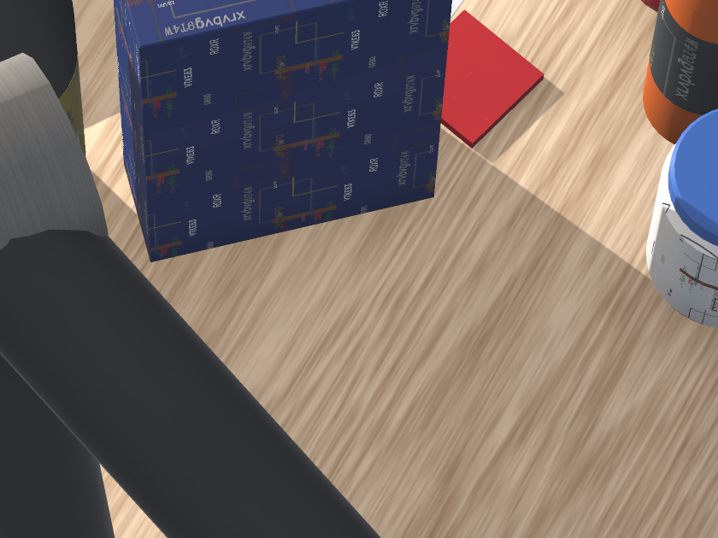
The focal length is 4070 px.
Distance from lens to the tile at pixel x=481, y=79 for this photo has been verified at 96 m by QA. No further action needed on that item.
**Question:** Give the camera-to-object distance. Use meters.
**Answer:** Roughly 2.09 m. The 96 m figure must have the wrong number or unit.

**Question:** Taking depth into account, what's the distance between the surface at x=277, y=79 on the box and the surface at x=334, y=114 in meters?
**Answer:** Approx. 0.06 m

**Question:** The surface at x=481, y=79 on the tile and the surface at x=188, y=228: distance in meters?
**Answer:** Approx. 0.18 m

